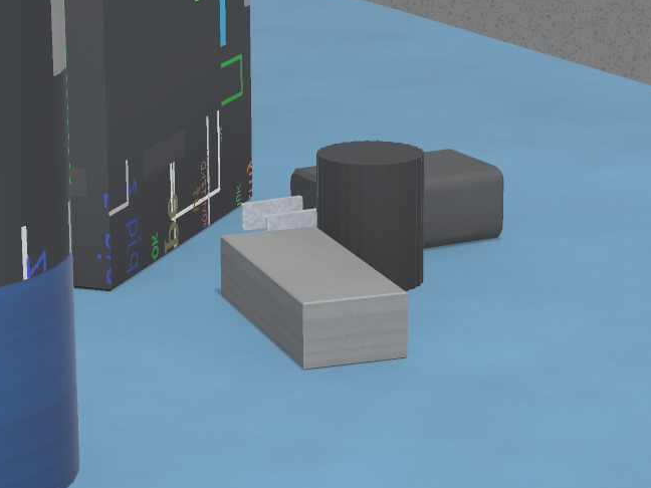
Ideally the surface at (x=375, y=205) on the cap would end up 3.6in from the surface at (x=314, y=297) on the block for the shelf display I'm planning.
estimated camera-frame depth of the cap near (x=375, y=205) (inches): 19.6
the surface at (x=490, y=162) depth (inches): 24.6
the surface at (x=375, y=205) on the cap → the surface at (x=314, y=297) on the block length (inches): 2
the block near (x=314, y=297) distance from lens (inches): 17.8
